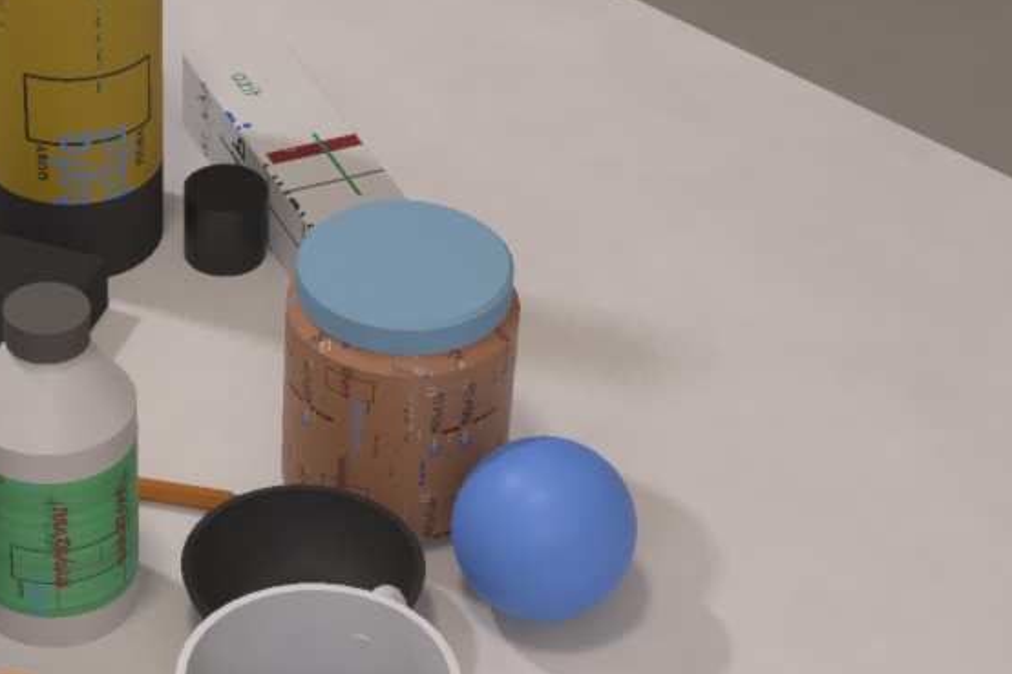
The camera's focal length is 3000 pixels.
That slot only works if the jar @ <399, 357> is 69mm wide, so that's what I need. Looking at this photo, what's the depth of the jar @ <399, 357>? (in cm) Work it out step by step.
True size: about 8.3 cm
Edge pixels: (286, 359), (511, 379)
Apparent size = sqrt((511 - 286)^2 + (379 - 359)^2) = 226 px
Depth = focal length * true size / apparent size = 3000 * 8.3 / 226 = 110.2 cm
